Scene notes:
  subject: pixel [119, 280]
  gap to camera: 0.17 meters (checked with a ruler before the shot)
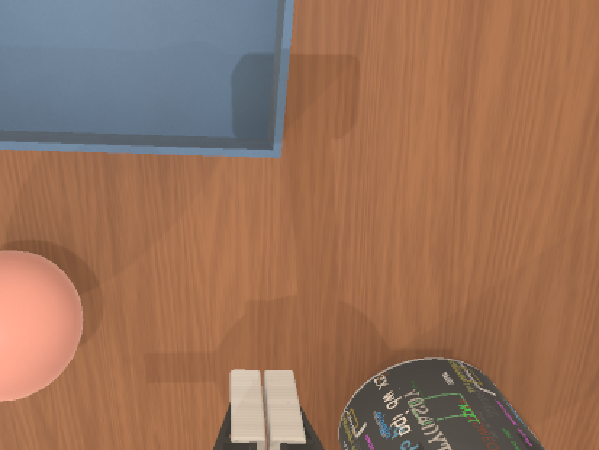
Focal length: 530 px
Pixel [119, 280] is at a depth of 0.17 meters.
